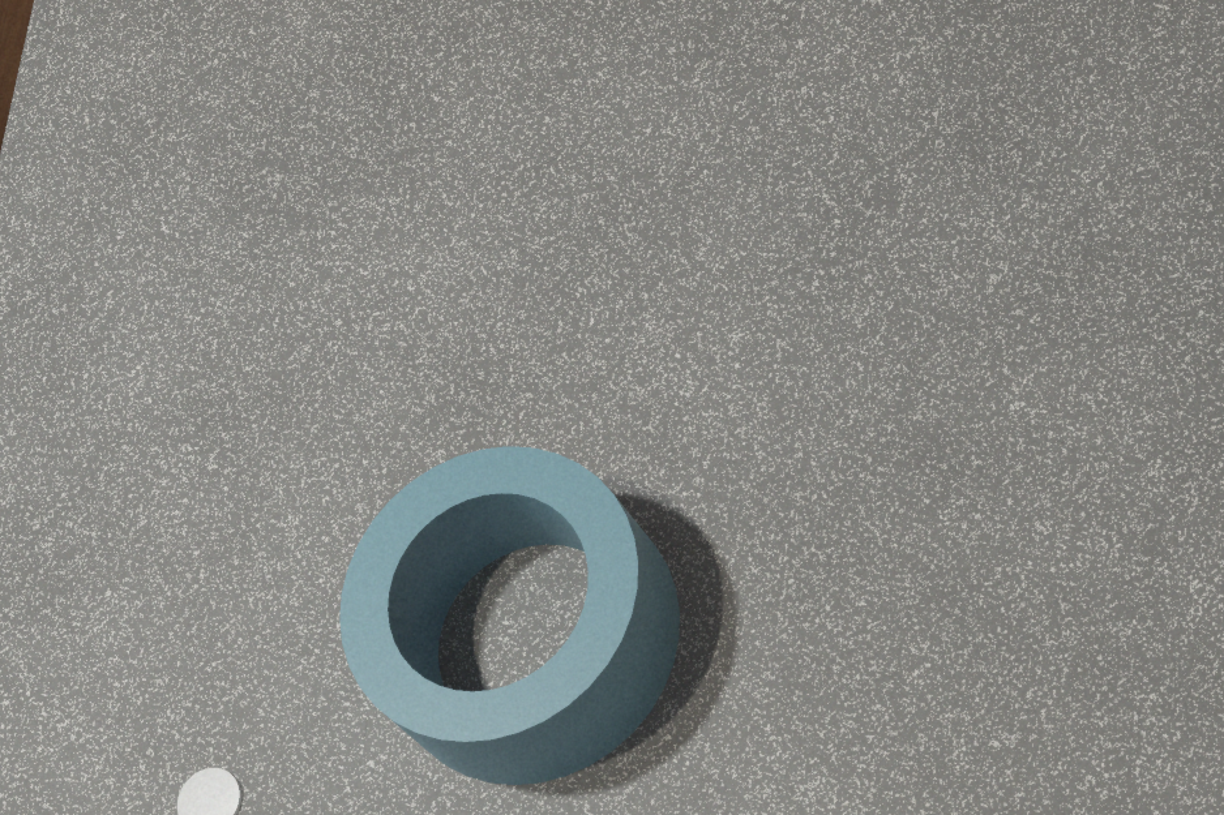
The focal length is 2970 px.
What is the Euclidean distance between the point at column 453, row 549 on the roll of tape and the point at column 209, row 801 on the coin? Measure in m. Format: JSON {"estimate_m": 0.132}
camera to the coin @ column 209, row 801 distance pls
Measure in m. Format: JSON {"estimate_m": 1.105}
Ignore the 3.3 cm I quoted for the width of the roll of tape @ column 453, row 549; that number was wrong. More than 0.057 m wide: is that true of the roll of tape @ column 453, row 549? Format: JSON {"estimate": true}
